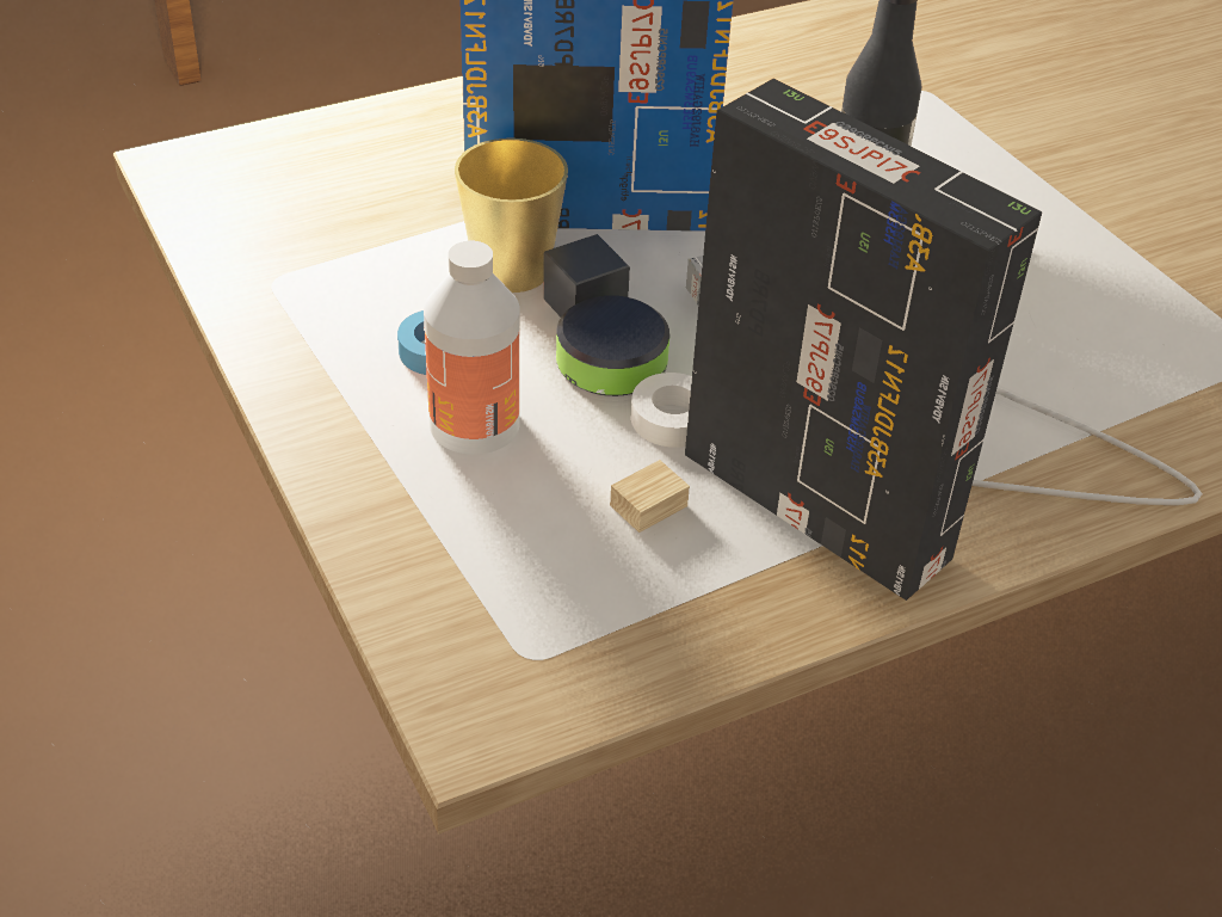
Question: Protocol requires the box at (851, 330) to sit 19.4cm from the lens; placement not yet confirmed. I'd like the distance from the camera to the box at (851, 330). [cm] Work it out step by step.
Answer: Actual size ≈ 20.4 cm
Endpoints: (700, 303), (998, 380)
Size in pixels = sqrt((998 - 700)^2 + (380 - 303)^2) = 308 px
Focal length ≈ 1680 px
Depth = focal length * actual size / size in pixels = 1680 * 20.4 / 308 = 111.3 cm
